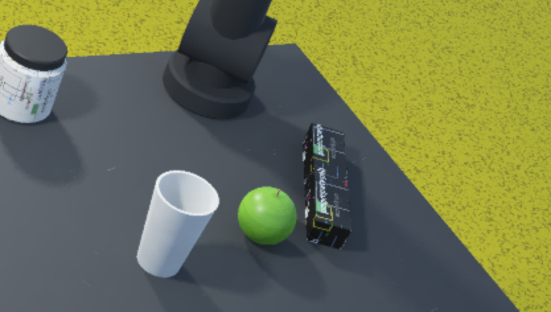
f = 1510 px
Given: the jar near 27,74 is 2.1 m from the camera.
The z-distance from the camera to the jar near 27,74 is 2.1 m.
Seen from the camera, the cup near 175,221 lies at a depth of 1.94 m.
